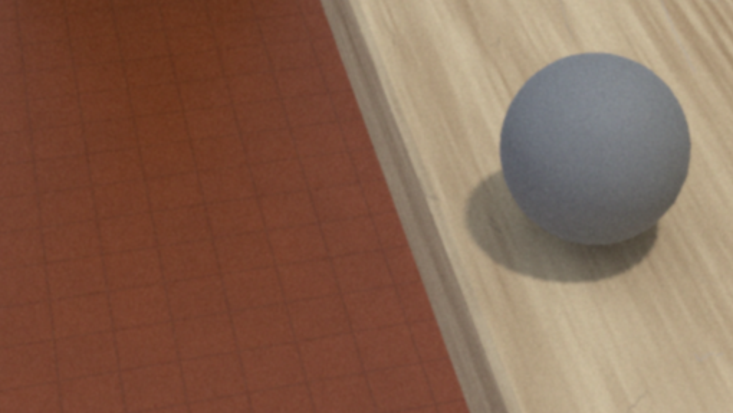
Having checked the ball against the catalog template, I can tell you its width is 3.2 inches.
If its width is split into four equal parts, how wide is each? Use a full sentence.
Going by the figure you gave, it's 0.8 inches.
